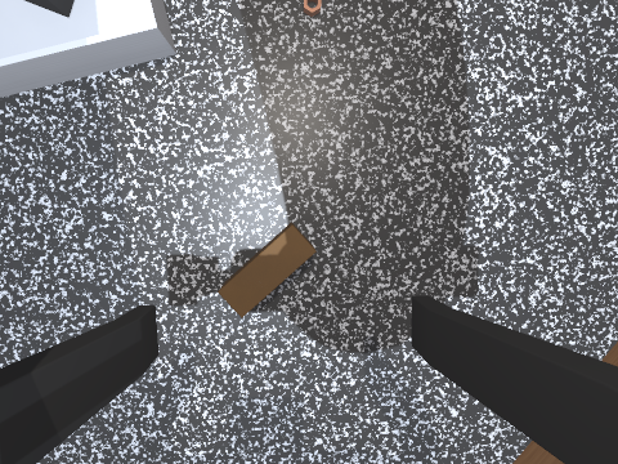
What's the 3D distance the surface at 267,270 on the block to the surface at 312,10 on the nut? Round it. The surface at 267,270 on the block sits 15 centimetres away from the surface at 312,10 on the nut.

15 centimetres.

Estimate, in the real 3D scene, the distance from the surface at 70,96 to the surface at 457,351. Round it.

24 centimetres.

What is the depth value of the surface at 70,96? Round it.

20 centimetres.

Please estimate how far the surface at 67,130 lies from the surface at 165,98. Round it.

6 centimetres.

